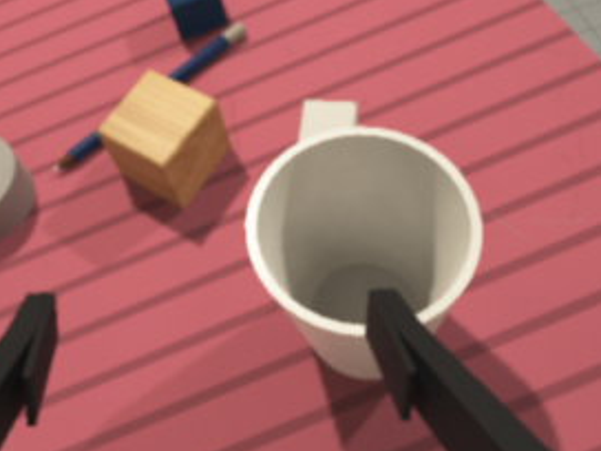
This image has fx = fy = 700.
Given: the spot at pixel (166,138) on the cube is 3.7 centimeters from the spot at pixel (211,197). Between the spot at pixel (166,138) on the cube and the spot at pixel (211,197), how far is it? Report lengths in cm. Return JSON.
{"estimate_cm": 3.7}
